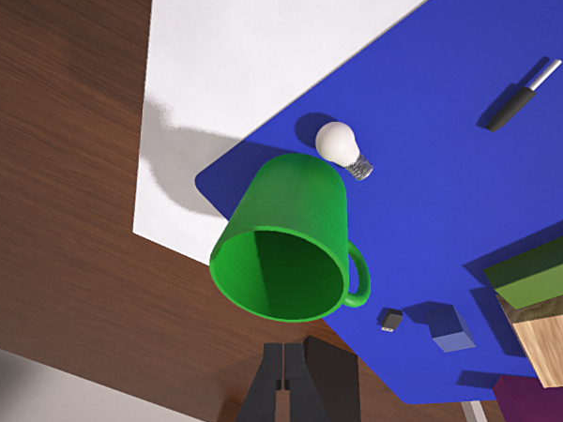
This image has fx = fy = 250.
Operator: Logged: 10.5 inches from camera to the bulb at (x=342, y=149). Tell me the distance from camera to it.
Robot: Seen from the camera, the bulb at (x=342, y=149) lies at a depth of 10.5 inches.
